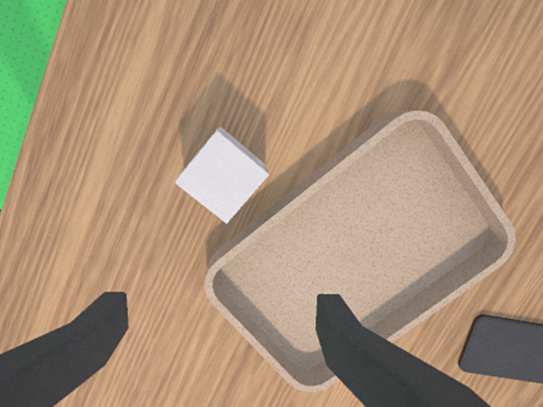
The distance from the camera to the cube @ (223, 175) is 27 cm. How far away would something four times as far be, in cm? 108 cm
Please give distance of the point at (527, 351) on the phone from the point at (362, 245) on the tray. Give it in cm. 20.3 cm
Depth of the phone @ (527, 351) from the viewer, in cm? 37.8 cm
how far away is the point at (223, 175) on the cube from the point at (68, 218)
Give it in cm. 15.4 cm
